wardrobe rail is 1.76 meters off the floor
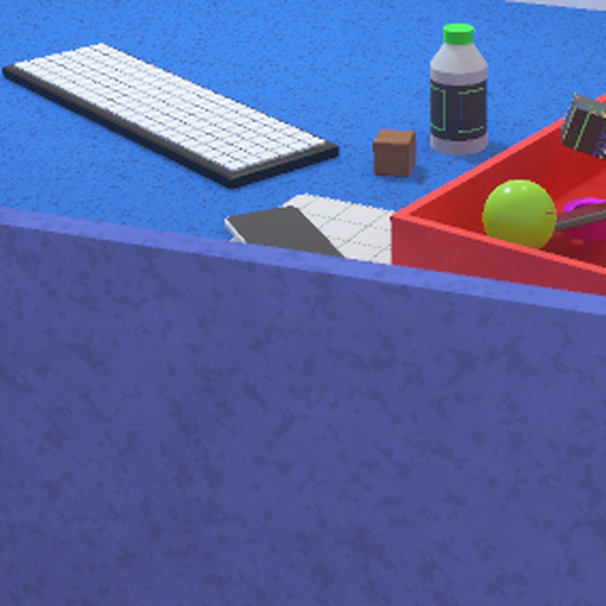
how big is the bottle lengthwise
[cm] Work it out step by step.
Depth ≈ 176.6 cm
Edge pixels: (459, 24), (459, 153)
Apparent span = 153 − 24 = 129 px
Focal length ≈ 1780 px
True span = depth × apparent span ÷ focal length = 176.6 × 129 ÷ 1780 = 12.8 cm
